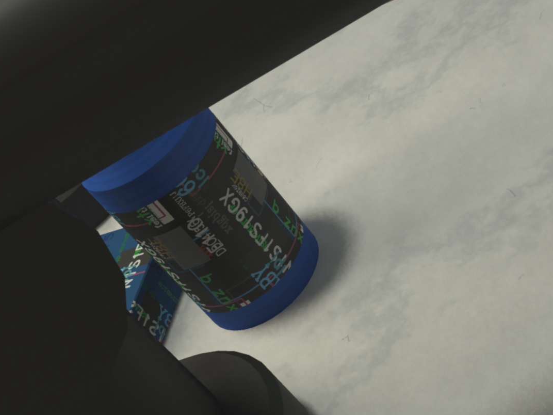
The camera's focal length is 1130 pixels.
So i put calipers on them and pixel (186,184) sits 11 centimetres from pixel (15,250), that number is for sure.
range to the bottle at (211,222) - 38 centimetres
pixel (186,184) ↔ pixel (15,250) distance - 11 centimetres
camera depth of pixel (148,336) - 32.7 centimetres
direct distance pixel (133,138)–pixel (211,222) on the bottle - 14.1 centimetres
